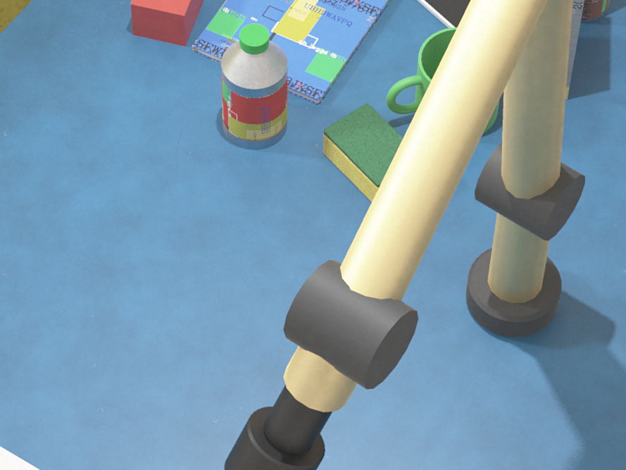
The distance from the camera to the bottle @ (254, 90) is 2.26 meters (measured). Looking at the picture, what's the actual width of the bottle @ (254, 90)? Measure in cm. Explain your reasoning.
Depth = 226.0 cm (as stated)
Endpoints: (222, 86), (286, 86)
Size in pixels = 286 - 222 = 64 px
Focal length ~ 2220 px
Actual size = depth * size in pixels / focal length = 226.0 * 64 / 2220 = 6.5 cm
